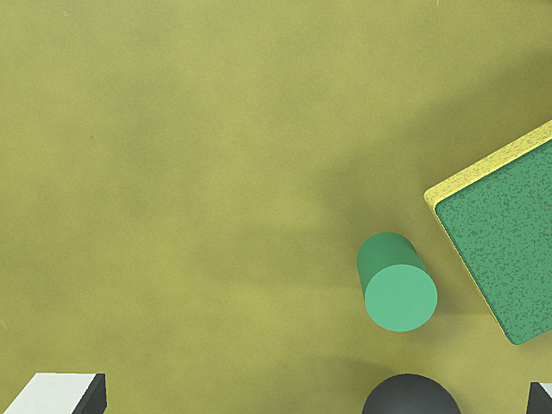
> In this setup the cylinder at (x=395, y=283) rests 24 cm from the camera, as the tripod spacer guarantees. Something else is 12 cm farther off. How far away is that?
It works out to 36 cm.
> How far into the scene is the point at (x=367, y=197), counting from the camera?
The camera is 28.3 cm from the point at (x=367, y=197).
